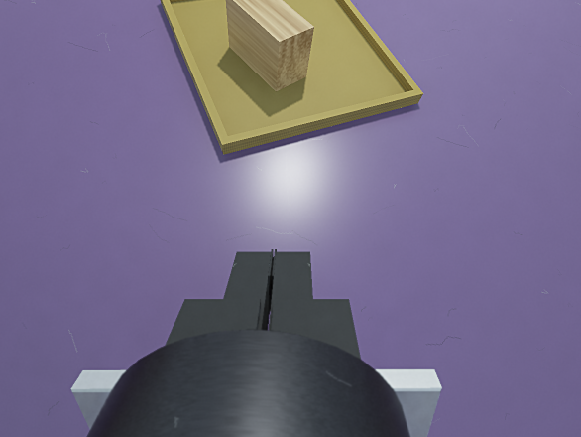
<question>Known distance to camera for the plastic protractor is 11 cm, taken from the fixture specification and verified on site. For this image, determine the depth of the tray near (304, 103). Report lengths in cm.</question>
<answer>27 cm</answer>
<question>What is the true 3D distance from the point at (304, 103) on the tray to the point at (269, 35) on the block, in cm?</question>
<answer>6 cm</answer>
